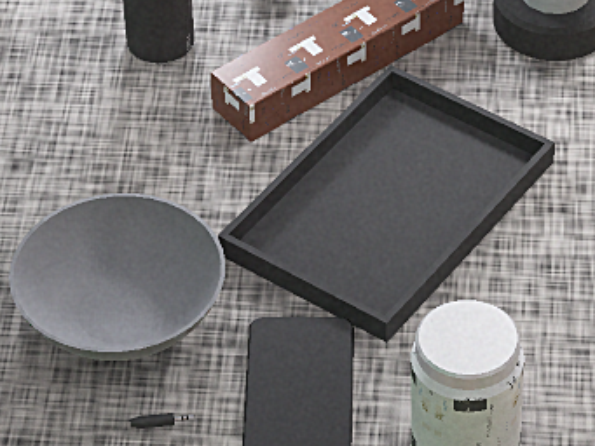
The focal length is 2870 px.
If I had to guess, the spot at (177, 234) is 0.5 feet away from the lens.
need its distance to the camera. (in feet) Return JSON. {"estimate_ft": 6.7}
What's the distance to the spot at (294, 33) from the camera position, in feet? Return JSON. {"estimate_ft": 7.2}
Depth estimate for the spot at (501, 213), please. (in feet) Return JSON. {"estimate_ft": 6.9}
